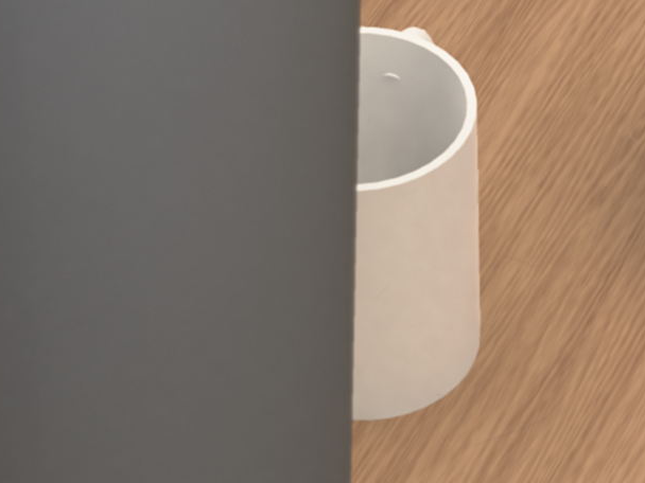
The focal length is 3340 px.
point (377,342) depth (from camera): 1136 mm.
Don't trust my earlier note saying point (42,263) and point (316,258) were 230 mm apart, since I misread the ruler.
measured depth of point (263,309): 570 mm.
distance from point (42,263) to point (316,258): 49 mm.
